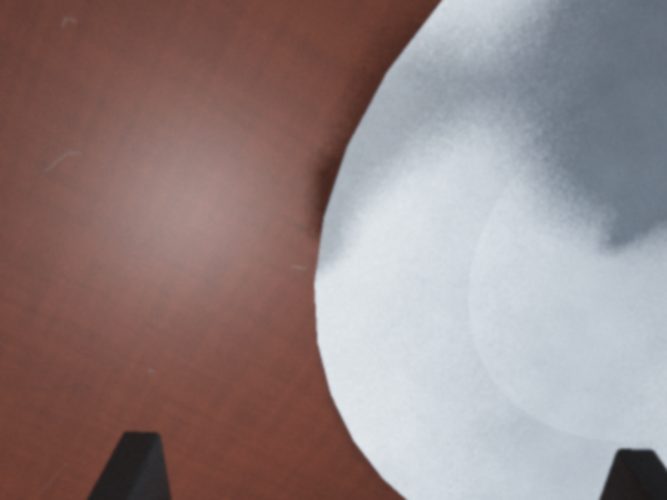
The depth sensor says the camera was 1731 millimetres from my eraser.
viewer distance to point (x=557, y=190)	159 millimetres
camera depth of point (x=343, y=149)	160 millimetres
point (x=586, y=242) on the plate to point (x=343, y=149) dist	81 millimetres
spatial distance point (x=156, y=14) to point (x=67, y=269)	85 millimetres
